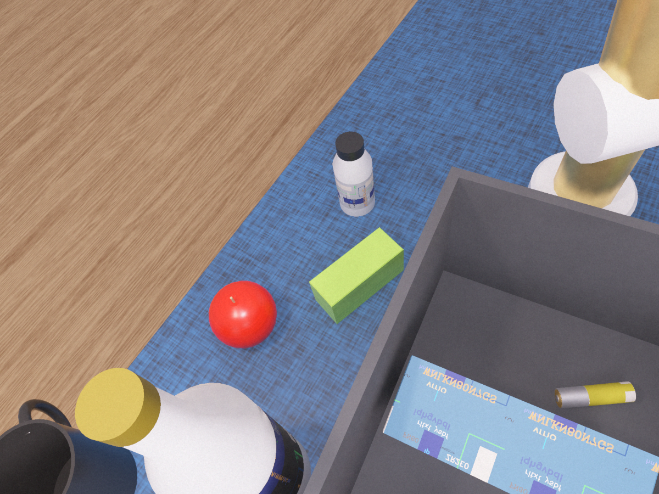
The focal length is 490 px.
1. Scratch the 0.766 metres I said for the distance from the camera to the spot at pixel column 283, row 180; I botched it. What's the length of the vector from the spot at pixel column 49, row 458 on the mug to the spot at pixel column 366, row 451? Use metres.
about 0.3 metres
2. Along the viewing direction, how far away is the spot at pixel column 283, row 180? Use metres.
about 0.64 metres
